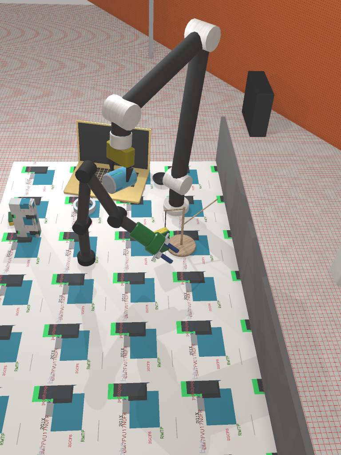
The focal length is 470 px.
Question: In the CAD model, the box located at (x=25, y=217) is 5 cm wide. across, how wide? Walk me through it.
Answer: Real size: about 5.0 cm (given)
So the width is 5.0 cm.
